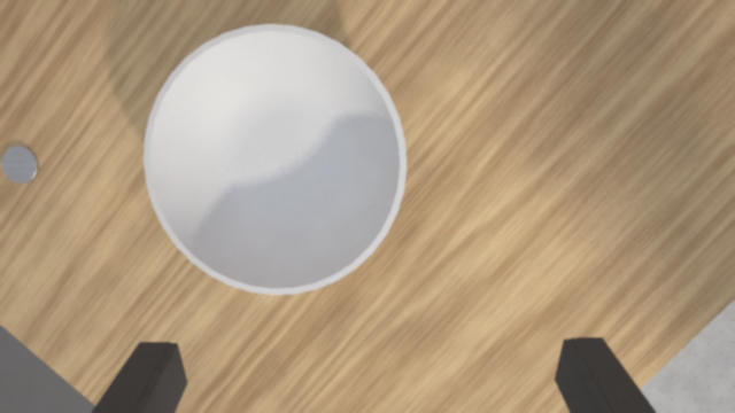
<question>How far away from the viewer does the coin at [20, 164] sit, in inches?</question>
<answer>10 inches.</answer>
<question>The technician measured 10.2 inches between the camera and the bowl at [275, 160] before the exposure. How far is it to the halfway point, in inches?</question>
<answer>5.1 inches.</answer>
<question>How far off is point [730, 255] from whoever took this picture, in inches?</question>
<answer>9.6 inches.</answer>
